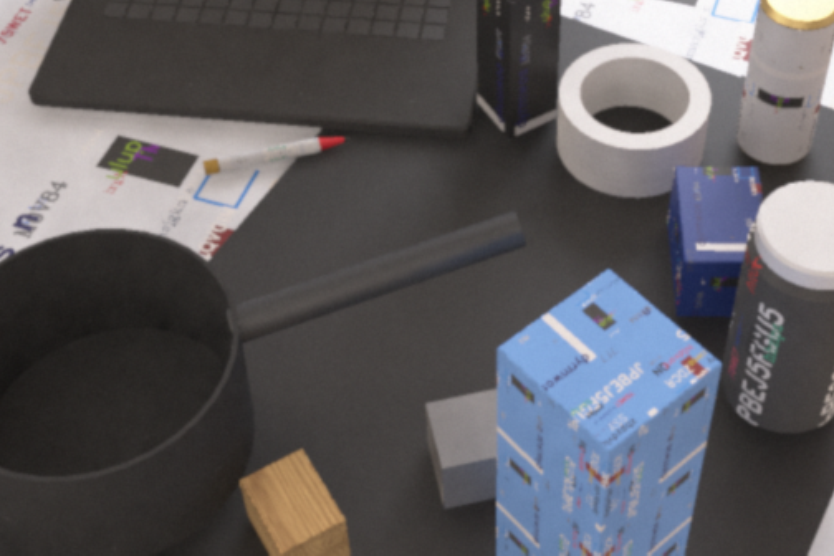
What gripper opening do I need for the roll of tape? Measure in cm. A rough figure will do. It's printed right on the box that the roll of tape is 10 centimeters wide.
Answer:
The span of the roll of tape from edge to edge is 10 centimeters.
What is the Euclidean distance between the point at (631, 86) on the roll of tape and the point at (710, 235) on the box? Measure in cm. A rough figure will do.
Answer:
Measured in 3D, the distance from the point at (631, 86) on the roll of tape to the point at (710, 235) on the box is 18 centimeters.
